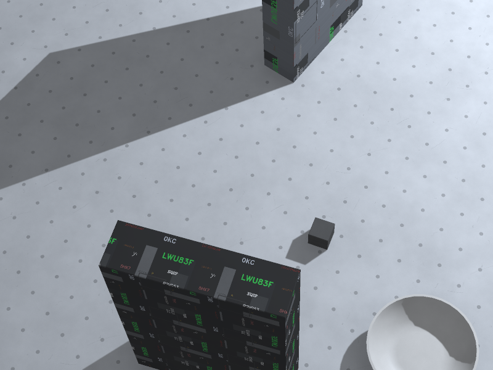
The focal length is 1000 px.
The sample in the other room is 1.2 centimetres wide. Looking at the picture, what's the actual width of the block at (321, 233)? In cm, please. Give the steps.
Depth ≈ 134.8 cm
Opposite edges: (310, 229), (331, 236)
Span in pixels = √((331 - 310)² + (236 - 229)²) = 22 px
Physical span = depth × span in pixels / focal length = 134.8 × 22 / 1000 = 3.0 cm
